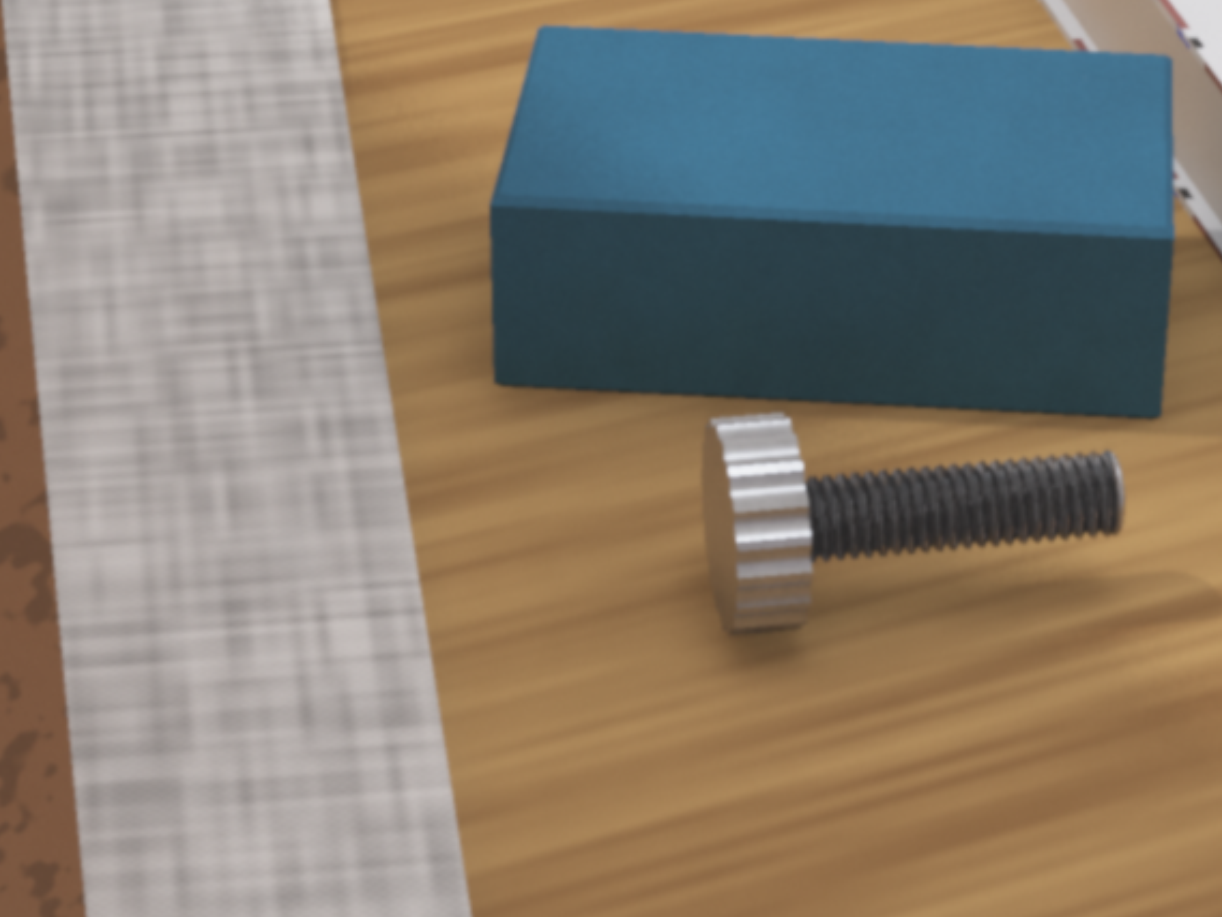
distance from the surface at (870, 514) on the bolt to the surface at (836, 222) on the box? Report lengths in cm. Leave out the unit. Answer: 3.8
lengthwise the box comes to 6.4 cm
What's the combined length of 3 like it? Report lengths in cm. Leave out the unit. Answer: 19.2
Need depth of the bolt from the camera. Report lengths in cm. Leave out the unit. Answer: 37.1
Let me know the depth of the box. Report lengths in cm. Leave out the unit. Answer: 39.8
